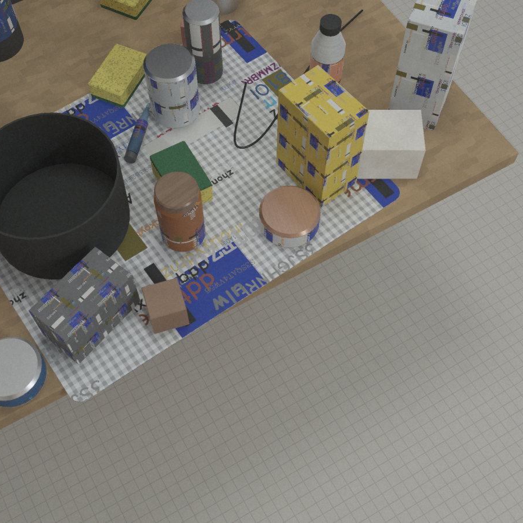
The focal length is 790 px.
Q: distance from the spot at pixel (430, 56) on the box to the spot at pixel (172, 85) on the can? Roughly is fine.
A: Looks like 36 cm.
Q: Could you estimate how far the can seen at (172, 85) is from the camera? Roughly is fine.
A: The camera is 111 cm from the can seen at (172, 85).
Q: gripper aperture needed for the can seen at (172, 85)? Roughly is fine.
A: Around 7 cm across.
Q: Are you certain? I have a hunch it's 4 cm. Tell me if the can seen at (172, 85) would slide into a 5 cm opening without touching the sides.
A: no
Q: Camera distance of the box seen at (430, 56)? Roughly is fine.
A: The camera is 107 cm from the box seen at (430, 56).
